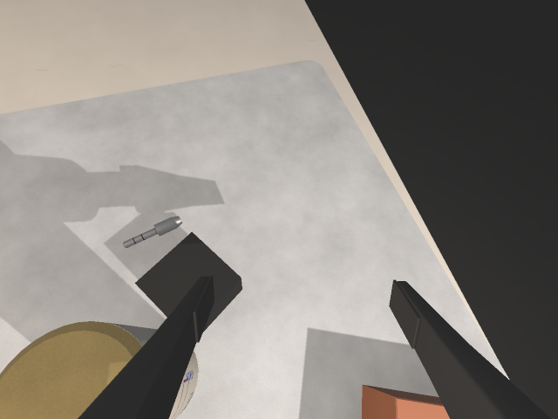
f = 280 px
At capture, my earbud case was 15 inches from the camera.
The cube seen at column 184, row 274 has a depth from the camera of 8 inches.
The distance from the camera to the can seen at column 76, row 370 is 4.6 inches.
